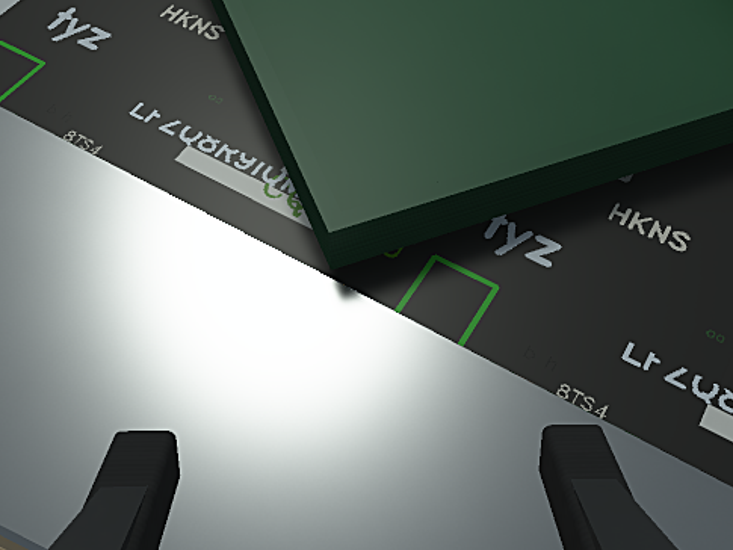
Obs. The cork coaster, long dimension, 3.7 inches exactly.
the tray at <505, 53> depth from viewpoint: 13.4 inches
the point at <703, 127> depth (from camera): 11.9 inches
